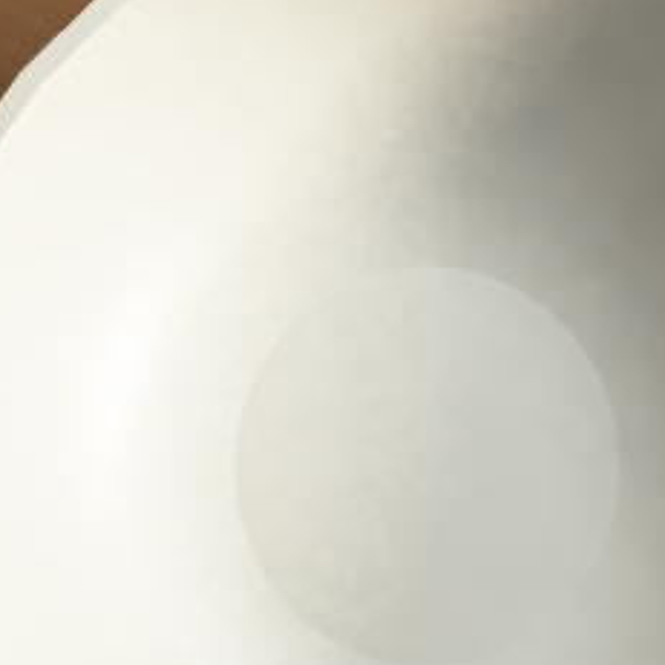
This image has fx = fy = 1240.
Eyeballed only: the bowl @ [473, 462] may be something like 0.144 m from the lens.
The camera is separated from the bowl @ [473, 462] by 0.225 m.
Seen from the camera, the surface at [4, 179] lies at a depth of 0.171 m.
